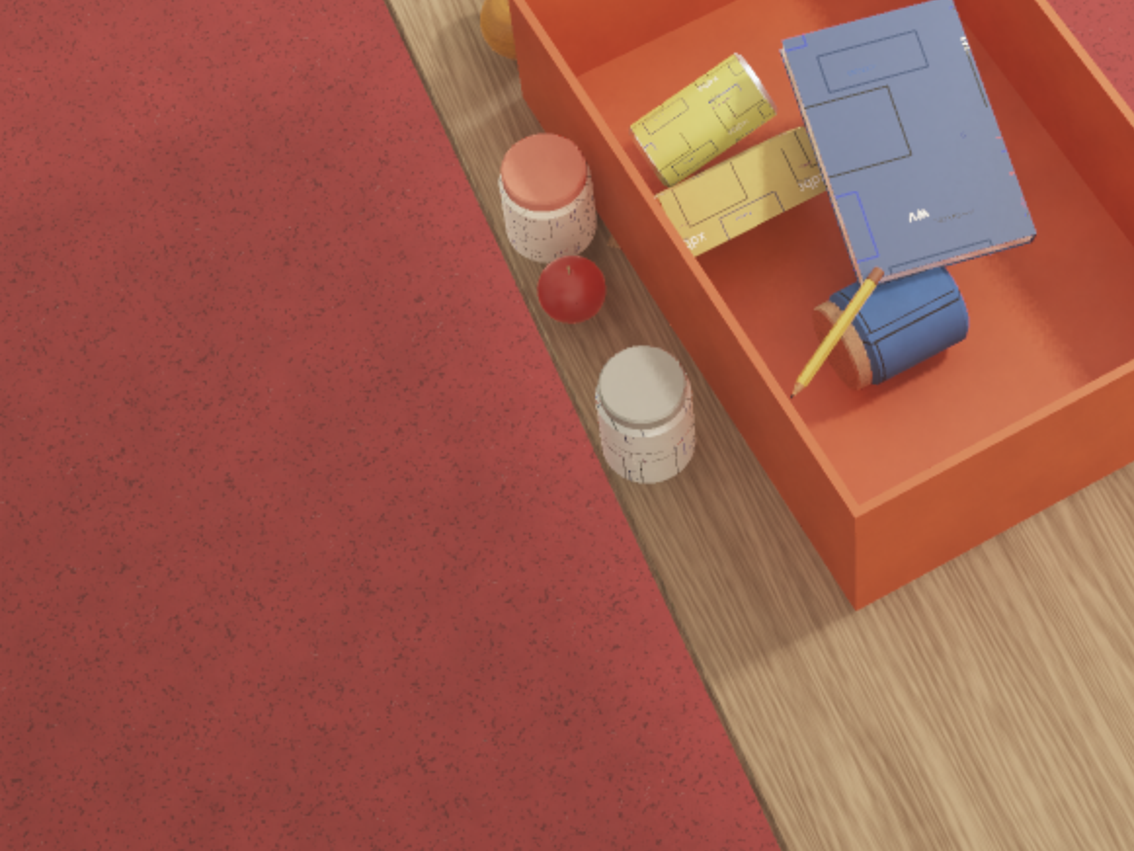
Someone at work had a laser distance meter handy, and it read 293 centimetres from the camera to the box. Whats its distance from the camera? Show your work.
Depth: about 293.0 cm, as given
Answer: 293.0 cm
